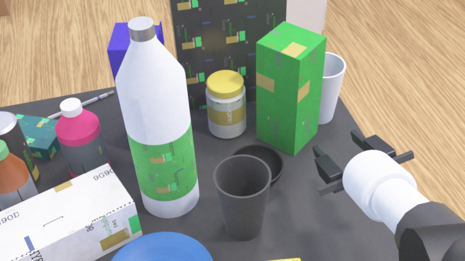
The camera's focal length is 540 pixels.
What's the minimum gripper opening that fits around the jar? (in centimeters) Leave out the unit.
6.4
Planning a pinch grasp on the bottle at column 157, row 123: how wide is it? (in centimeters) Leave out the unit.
8.5
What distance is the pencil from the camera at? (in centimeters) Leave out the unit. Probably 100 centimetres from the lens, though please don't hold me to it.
99.6
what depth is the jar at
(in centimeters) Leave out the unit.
86.2
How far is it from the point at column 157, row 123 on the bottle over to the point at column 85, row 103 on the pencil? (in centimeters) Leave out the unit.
37.3
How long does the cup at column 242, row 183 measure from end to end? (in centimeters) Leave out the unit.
12.3
